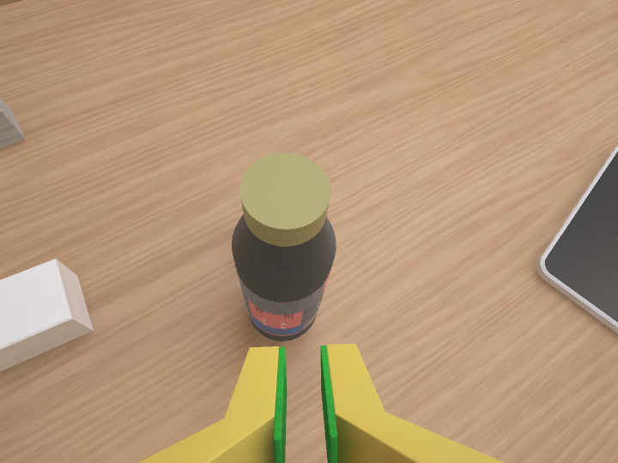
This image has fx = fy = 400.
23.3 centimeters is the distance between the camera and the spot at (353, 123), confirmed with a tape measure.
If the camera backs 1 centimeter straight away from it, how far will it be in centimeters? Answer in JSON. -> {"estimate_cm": 24.3}
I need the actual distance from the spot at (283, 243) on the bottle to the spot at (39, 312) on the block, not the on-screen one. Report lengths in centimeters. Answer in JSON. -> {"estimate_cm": 11.5}
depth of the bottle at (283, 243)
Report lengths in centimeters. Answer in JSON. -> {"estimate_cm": 9.6}
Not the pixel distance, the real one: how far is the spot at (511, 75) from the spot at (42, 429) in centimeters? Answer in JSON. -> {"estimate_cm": 31.4}
